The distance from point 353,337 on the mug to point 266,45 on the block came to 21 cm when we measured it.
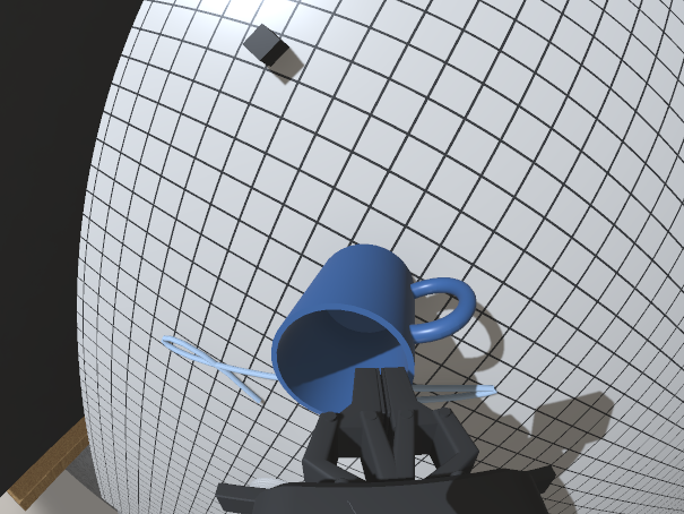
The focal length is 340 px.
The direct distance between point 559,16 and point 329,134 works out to 18.5 cm.
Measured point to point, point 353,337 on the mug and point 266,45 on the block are 21 cm apart.
